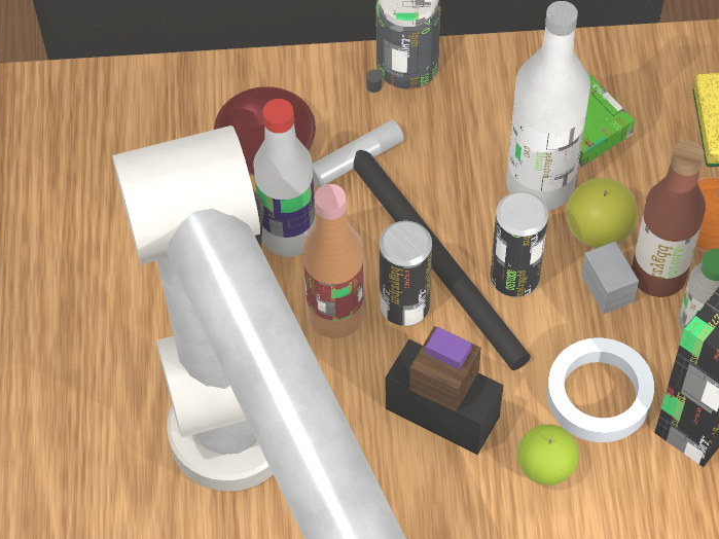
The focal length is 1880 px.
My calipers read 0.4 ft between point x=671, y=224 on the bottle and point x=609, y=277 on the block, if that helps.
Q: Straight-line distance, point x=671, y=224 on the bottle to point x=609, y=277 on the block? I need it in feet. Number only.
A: 0.4
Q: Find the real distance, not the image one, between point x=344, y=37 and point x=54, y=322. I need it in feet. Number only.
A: 3.4
